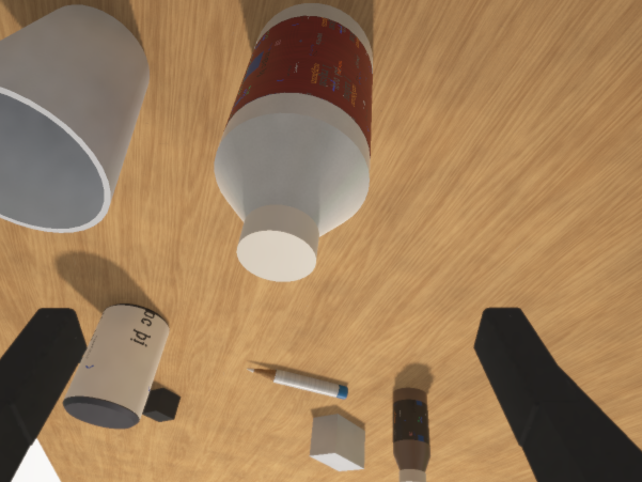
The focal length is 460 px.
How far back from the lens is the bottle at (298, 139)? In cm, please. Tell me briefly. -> About 17.4 cm.
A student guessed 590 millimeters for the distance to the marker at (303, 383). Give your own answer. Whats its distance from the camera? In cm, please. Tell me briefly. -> Depth: 55.7 cm.
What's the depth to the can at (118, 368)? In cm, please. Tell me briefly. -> Approximately 42.8 cm.
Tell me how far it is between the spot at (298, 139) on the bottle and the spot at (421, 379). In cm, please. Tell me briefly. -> 44.4 cm
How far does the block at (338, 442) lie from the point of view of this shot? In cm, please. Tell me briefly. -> About 62.9 cm from the camera.
